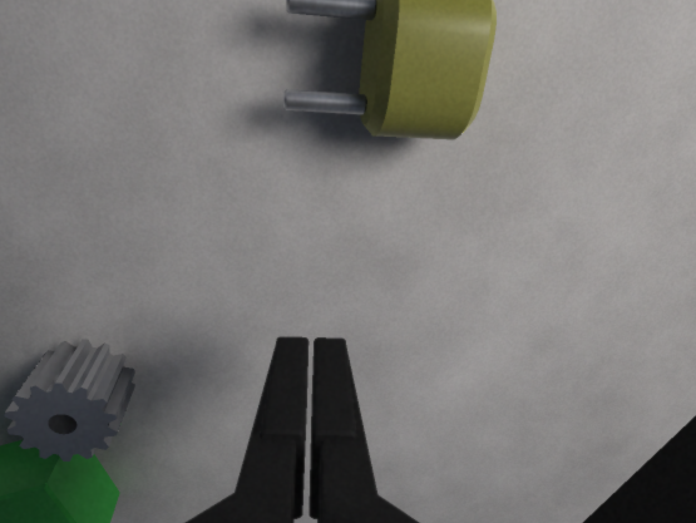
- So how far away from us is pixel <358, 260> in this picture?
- 13 centimetres
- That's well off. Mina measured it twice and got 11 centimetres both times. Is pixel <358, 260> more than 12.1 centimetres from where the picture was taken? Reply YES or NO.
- NO
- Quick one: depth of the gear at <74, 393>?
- 9.3 centimetres
